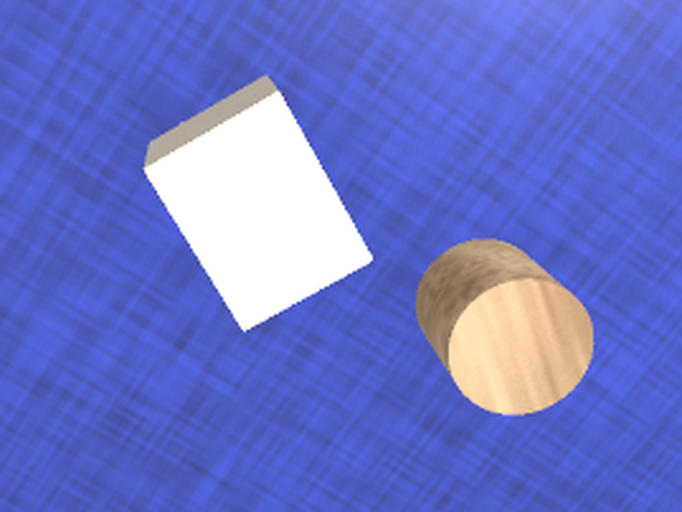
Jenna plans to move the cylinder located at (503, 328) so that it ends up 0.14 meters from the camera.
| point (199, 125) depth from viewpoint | 0.211 meters |
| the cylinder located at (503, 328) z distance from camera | 0.223 meters |
